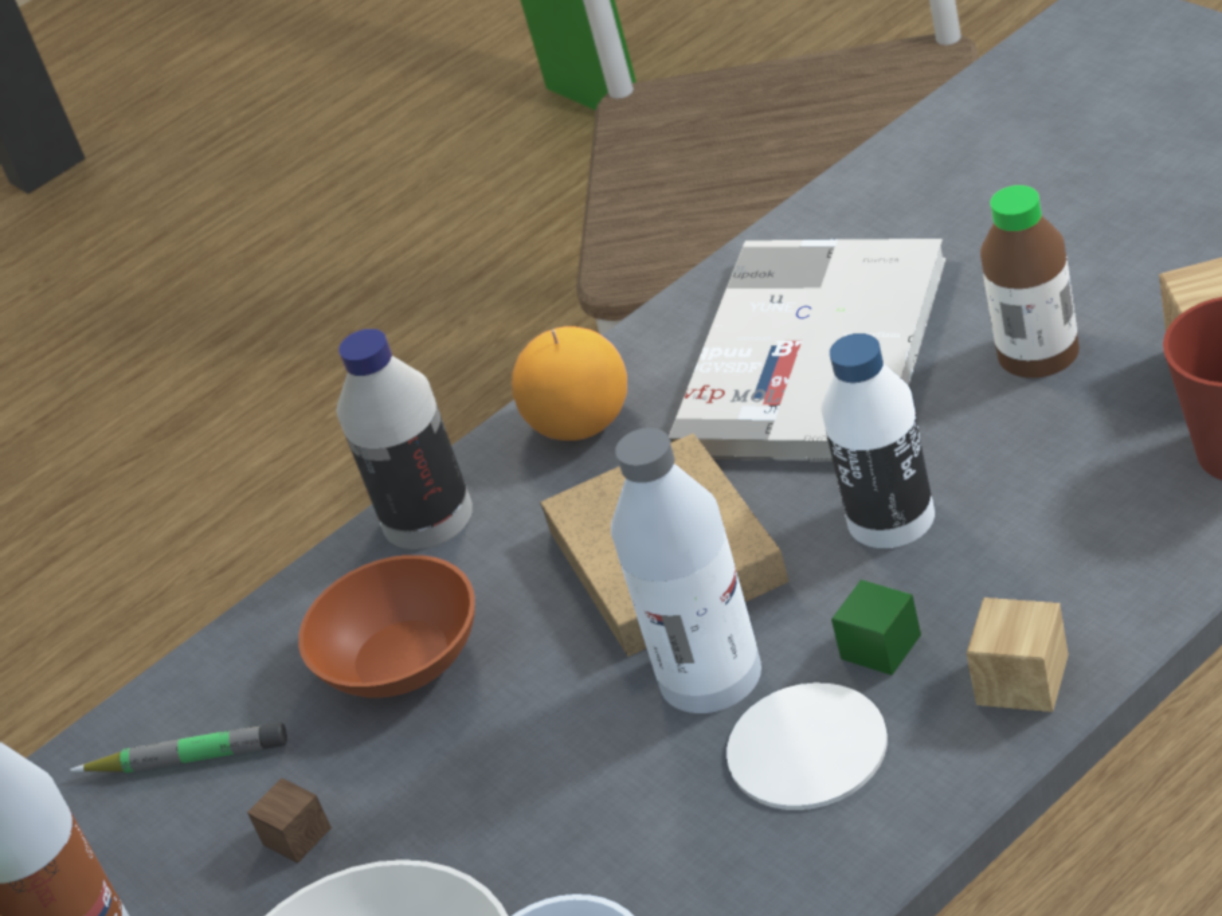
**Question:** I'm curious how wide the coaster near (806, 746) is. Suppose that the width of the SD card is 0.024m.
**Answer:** 0.09m

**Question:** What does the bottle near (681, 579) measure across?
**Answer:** 0.06m

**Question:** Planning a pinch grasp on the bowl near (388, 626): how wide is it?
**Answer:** 0.11m

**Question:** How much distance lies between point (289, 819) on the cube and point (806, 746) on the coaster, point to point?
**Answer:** 0.29m

